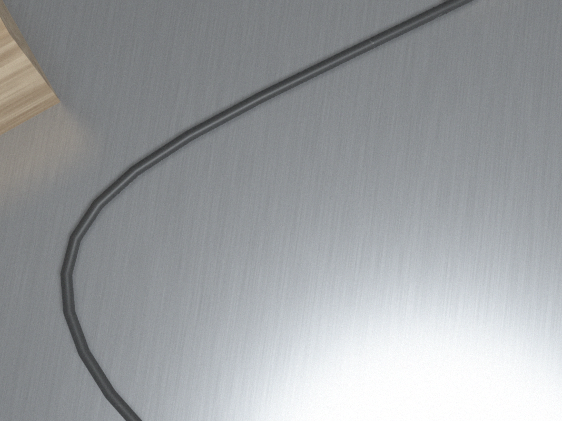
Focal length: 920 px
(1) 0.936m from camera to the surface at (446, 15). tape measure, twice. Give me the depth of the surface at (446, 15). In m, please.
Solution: 0.936m
